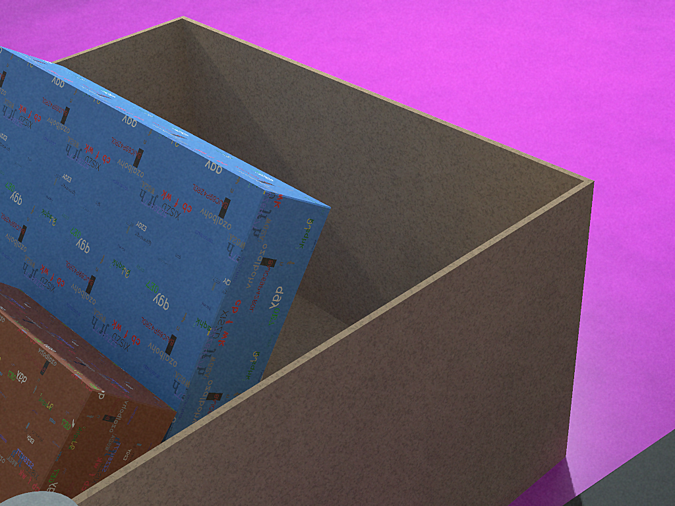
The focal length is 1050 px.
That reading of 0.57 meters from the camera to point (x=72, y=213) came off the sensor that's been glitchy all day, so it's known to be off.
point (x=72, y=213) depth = 0.64 meters.
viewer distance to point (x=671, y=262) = 0.91 meters.
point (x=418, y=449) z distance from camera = 0.58 meters.
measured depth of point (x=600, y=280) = 0.9 meters.
